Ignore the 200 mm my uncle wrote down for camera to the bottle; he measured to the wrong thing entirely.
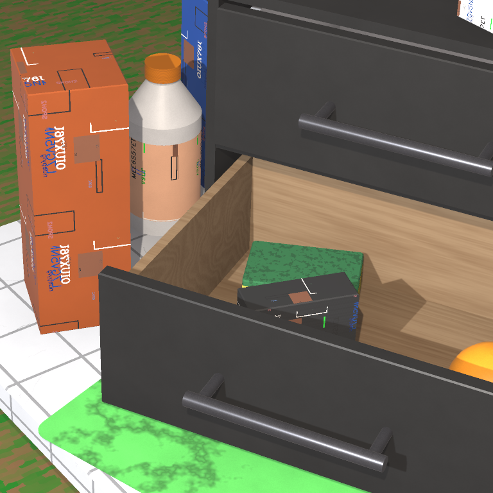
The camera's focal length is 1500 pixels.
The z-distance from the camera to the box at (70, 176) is 1096 mm.
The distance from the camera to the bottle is 1240 mm.
